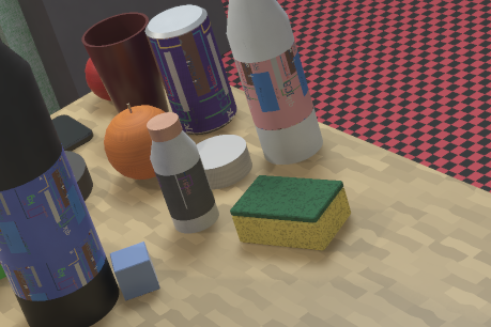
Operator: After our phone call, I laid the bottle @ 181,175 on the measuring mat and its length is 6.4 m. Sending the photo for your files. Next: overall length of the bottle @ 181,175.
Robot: 6.4 m can't be right. It looks like about 0.12 m.
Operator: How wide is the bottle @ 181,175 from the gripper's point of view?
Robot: 0.04 m
